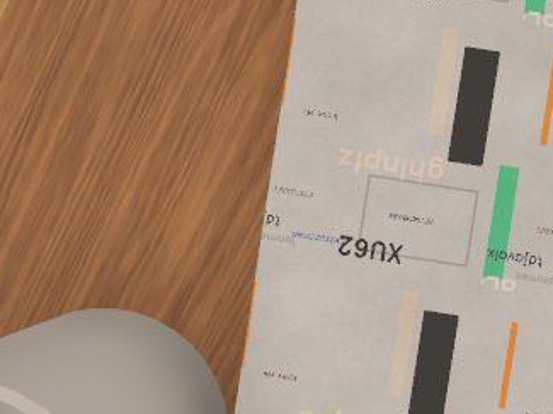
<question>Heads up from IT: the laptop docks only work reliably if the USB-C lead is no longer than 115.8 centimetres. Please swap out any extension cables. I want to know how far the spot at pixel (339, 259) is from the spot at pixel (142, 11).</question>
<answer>10.7 centimetres</answer>
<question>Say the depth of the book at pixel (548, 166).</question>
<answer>18.8 centimetres</answer>
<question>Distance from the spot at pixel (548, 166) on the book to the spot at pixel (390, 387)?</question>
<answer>7.4 centimetres</answer>
